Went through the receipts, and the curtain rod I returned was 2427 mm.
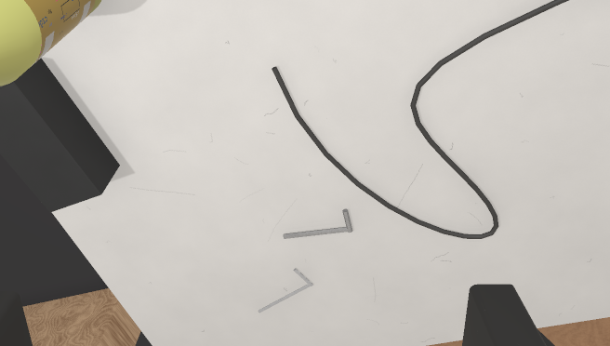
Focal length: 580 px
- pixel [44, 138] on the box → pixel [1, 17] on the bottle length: 139 mm
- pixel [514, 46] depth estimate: 374 mm
